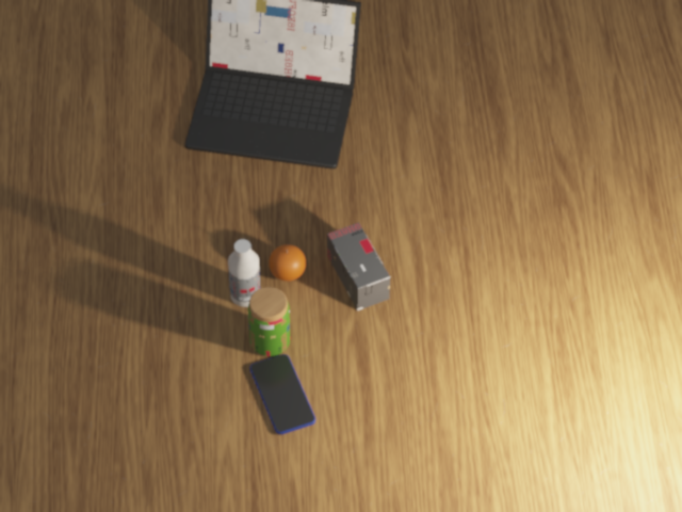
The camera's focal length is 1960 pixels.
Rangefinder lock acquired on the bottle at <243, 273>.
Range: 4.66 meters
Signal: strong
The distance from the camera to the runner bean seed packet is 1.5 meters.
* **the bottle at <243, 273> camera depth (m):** 4.66
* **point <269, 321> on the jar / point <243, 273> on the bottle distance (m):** 0.16
